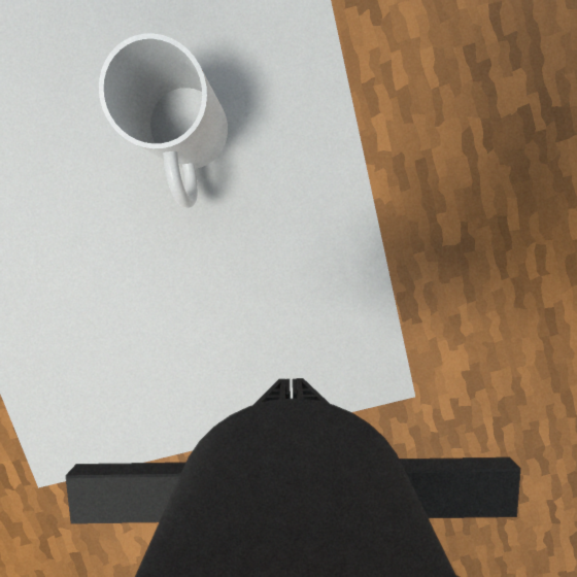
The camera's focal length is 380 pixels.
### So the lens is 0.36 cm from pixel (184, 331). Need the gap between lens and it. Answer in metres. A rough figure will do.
It looks closer to 0.36 m, so I'd double-check that 0.36 cm.

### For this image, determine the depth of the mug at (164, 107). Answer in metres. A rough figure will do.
About 0.32 m.

